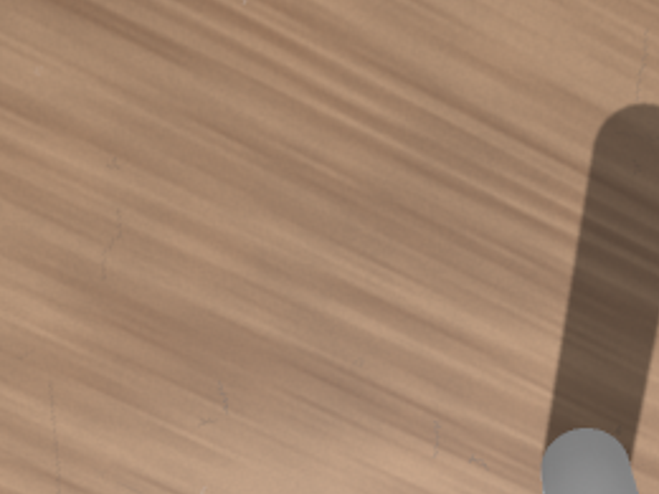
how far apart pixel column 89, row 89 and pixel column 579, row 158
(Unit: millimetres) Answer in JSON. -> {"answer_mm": 80}
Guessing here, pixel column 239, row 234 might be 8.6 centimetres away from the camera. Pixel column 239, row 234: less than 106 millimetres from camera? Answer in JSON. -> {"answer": false}
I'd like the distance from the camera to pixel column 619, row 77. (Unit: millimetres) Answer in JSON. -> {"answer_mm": 161}
